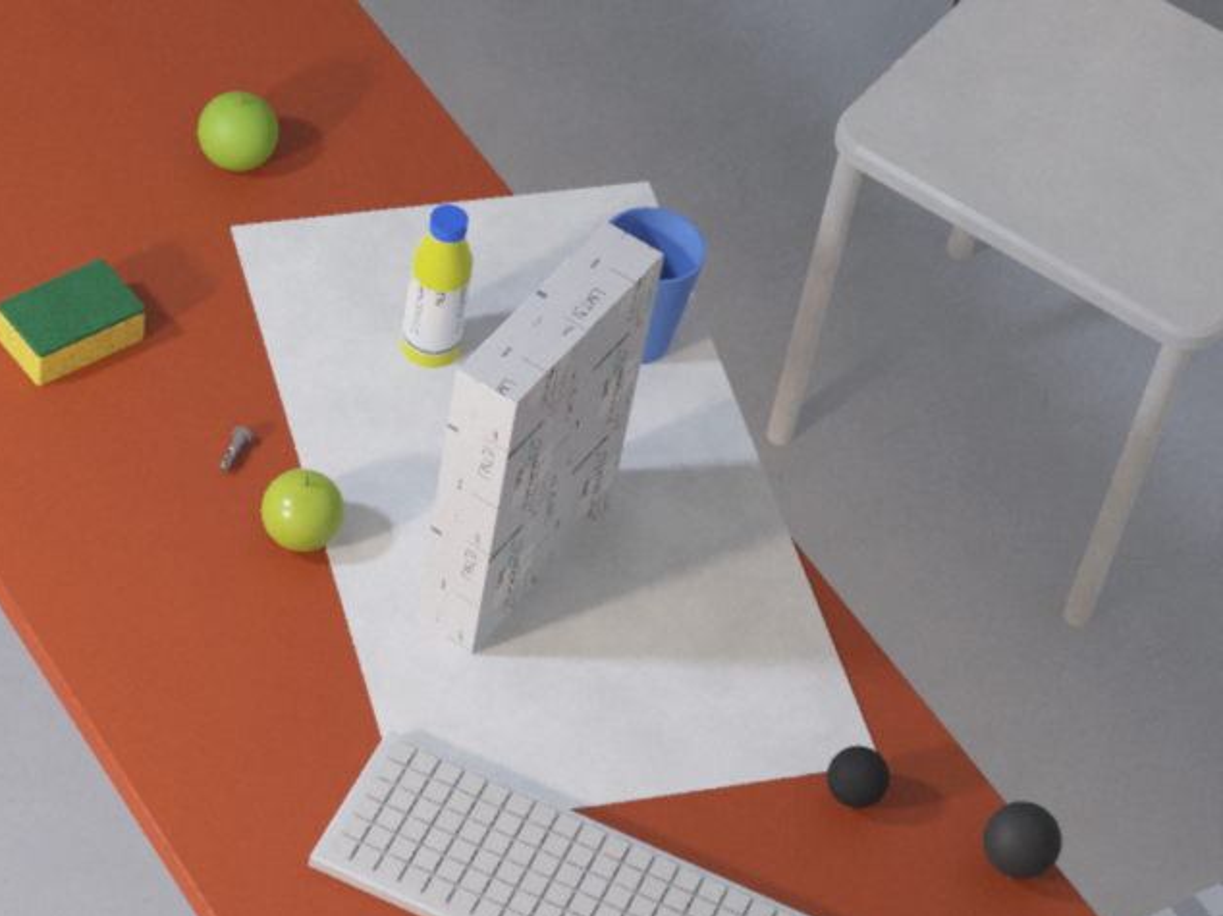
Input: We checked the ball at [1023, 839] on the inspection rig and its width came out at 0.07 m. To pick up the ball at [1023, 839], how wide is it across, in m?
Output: 0.07 m
